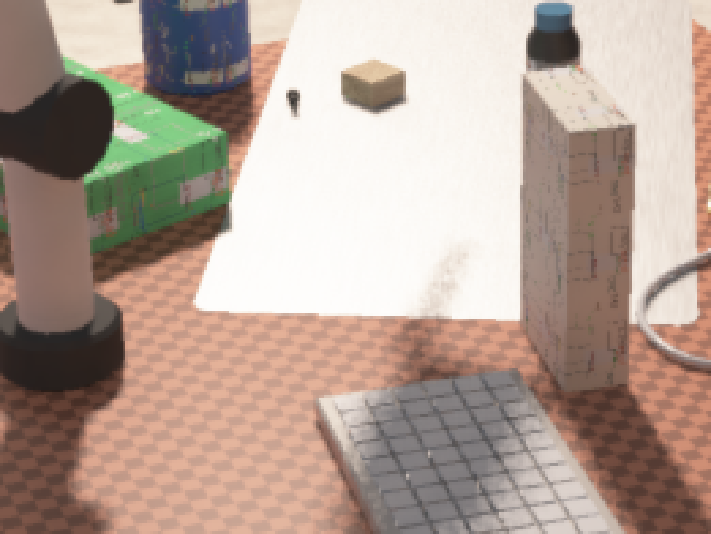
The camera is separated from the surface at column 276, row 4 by 4.03 m.
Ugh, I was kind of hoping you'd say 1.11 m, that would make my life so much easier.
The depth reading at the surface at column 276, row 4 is 4.03 m.
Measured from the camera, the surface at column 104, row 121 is 1.51 m away.
